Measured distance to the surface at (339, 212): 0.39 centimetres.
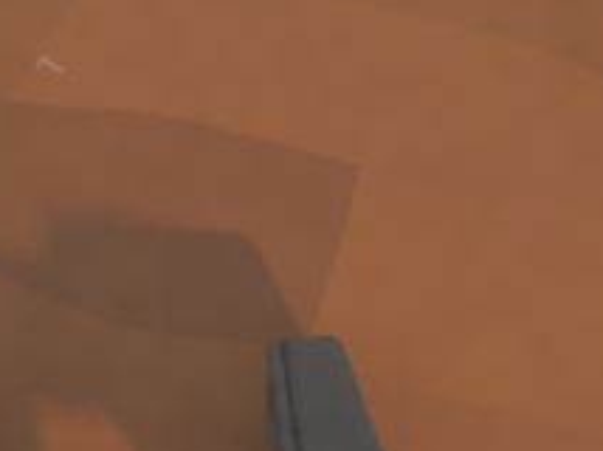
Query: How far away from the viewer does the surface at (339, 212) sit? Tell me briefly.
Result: About 15 centimetres, going by the photo. Is 0.39 centimetres a typo?
